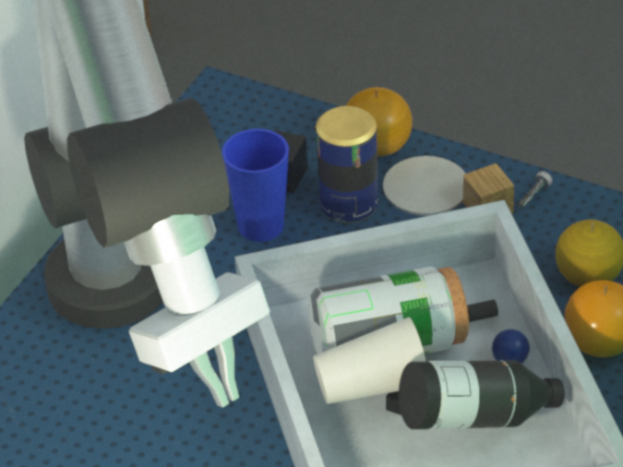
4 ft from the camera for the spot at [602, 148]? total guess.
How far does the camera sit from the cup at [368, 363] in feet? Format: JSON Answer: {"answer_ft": 6.9}
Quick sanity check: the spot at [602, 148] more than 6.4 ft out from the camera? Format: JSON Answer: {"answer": true}
